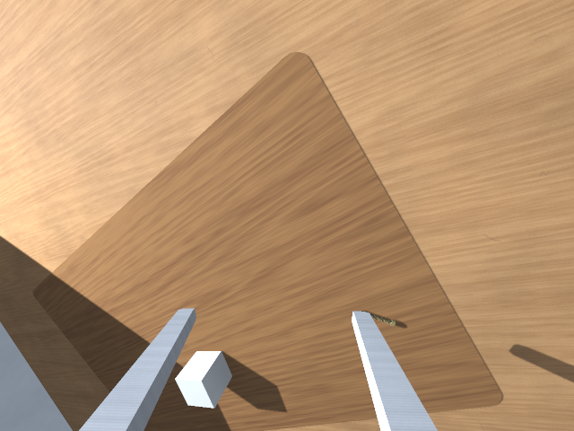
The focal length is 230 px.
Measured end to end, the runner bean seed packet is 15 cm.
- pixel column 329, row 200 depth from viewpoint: 15.5 cm
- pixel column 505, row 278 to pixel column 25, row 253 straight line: 48.7 cm
